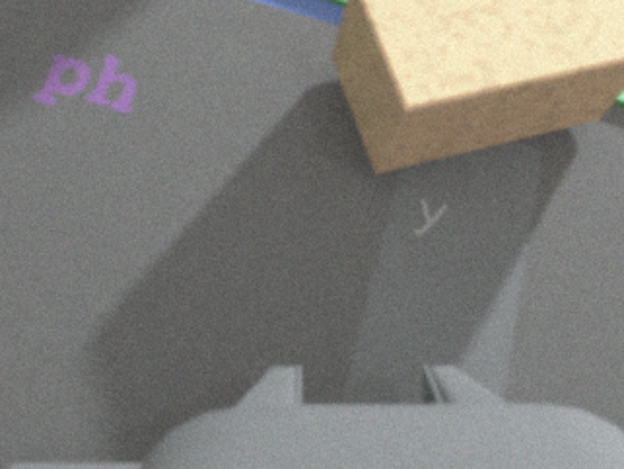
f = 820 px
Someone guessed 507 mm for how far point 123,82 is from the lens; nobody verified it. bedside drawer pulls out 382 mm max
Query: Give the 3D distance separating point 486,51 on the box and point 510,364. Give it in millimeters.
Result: Approximately 71 mm.
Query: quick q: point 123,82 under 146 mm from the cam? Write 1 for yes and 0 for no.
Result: 0
